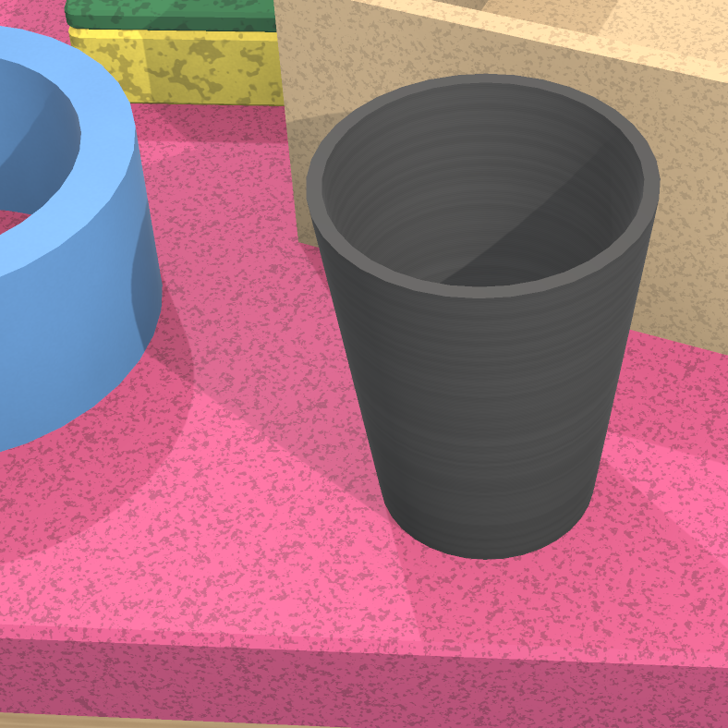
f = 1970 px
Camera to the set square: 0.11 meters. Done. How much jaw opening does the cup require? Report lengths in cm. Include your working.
Depth: about 37.0 cm
Edges: (346, 350), (641, 274)
Span in pixels = sqrt((641 - 346)^2 + (350 - 274)^2) = 305 px
Physical span = depth * span in pixels / focal length = 37.0 * 305 / 1970 = 5.7 cm
